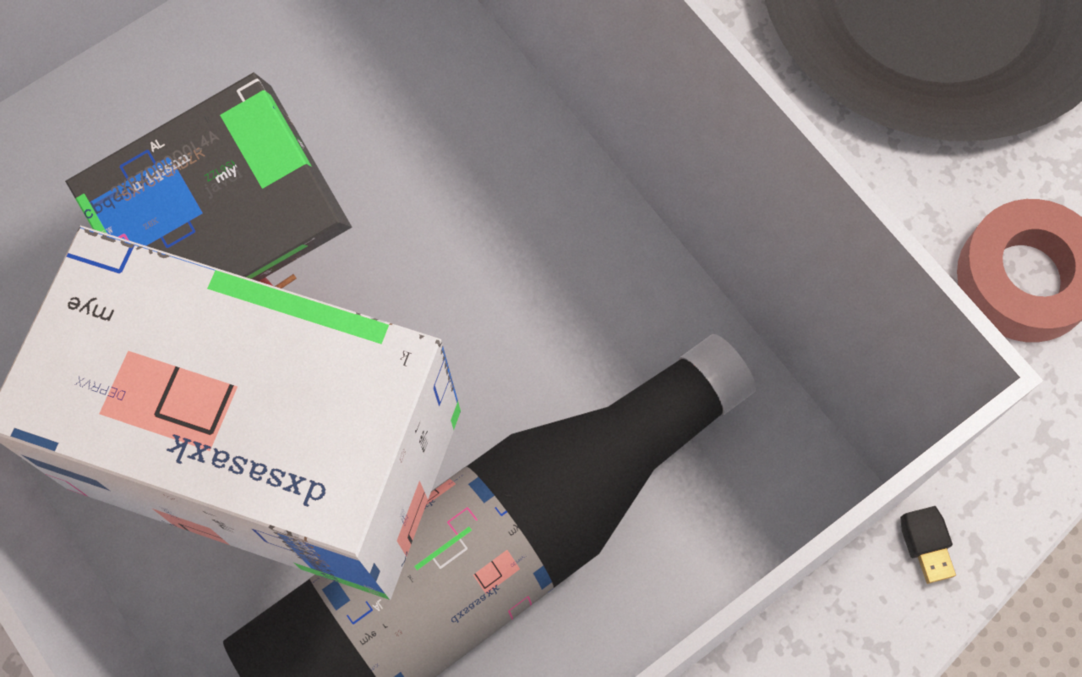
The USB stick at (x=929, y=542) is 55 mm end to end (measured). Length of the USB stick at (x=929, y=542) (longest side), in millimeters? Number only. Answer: 55
